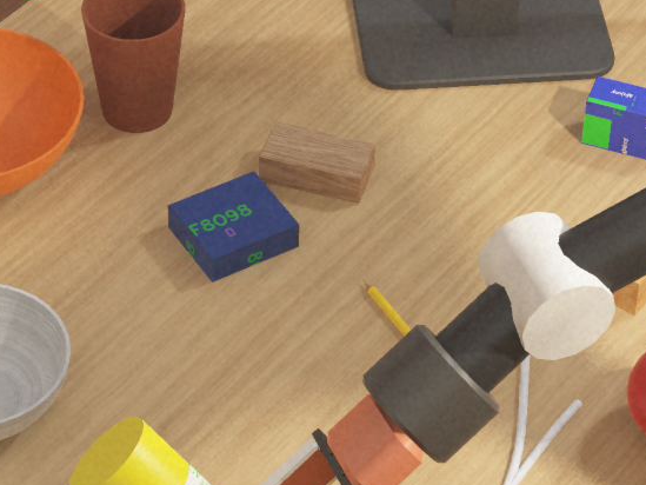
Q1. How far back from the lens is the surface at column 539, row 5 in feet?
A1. About 7.8 feet

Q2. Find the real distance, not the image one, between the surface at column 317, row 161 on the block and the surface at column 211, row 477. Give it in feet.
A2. About 1.1 feet

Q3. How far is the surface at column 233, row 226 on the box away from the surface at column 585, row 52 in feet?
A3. About 1.3 feet

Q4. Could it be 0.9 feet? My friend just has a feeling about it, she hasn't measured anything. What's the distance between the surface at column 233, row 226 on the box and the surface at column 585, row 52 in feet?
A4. About 1.3 feet

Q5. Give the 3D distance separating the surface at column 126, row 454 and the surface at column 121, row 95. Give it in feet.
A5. About 2.3 feet

